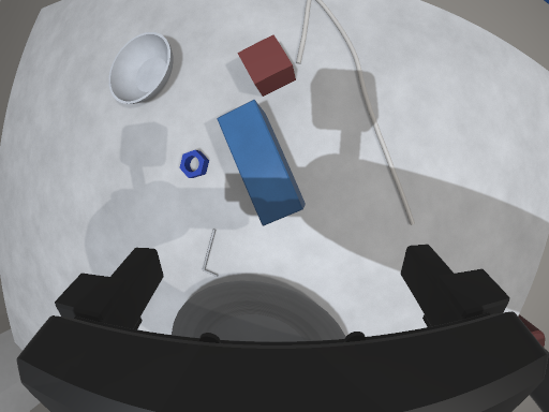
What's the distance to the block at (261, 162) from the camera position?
I'd say 8.1 in.
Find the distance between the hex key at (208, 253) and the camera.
Depth: 10.8 in.
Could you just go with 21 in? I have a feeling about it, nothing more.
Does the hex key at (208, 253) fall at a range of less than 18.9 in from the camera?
Yes.
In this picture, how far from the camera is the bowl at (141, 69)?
The bowl at (141, 69) sits about 10.5 in away.
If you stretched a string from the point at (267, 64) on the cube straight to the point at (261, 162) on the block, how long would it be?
roughly 3.6 in
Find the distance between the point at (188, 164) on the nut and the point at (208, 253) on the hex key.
I'd say 3.8 in.
